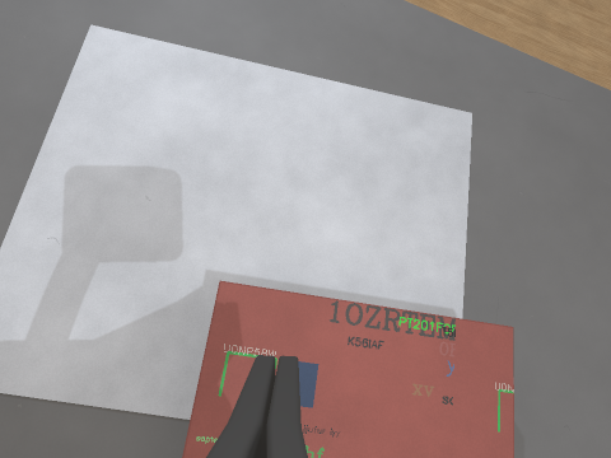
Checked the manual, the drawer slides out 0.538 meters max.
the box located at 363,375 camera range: 0.182 meters
